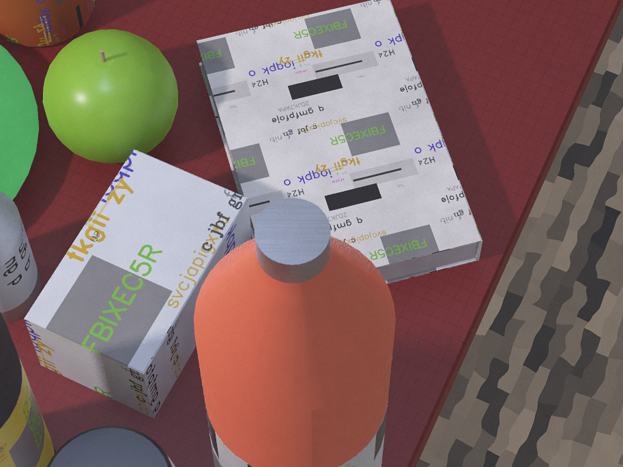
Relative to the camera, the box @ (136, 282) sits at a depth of 89.7 cm.
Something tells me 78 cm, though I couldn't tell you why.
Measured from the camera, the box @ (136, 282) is 89.7 cm away.
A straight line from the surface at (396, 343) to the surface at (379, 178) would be 10.2 cm long.
